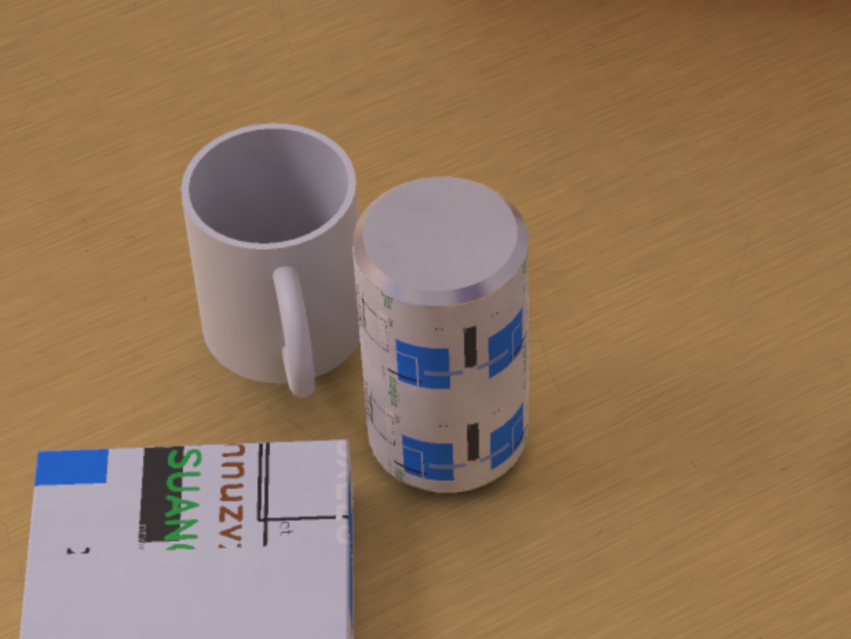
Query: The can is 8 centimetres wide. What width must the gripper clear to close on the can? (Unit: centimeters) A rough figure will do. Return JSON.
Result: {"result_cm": 8}
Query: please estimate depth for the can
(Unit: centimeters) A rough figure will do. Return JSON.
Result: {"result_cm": 114}
